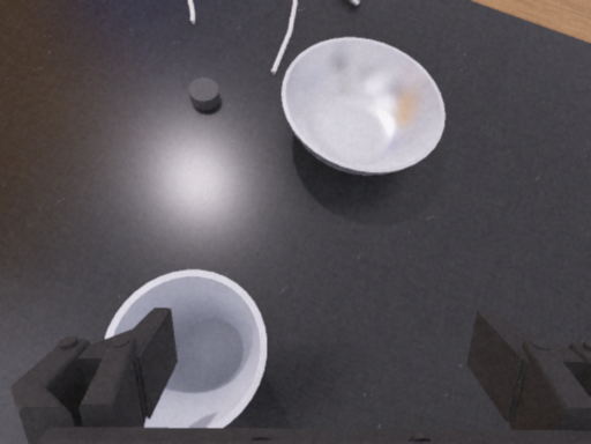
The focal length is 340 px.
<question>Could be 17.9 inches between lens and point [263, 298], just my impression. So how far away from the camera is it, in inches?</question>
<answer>~10 inches</answer>
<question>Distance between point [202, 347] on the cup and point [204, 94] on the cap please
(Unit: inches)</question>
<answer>~8.3 inches</answer>
